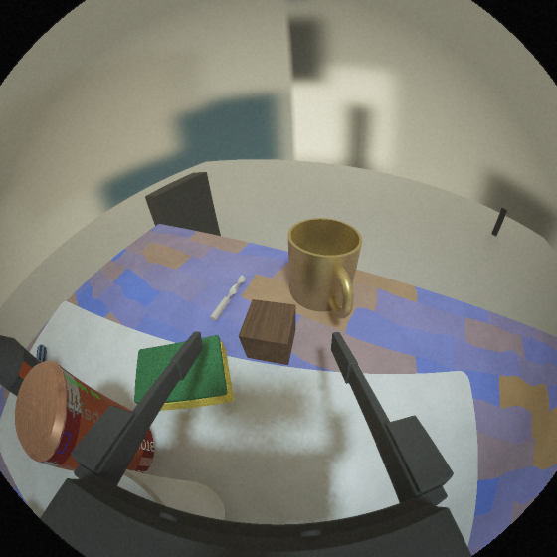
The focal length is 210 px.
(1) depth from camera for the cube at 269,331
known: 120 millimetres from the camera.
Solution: 120 millimetres
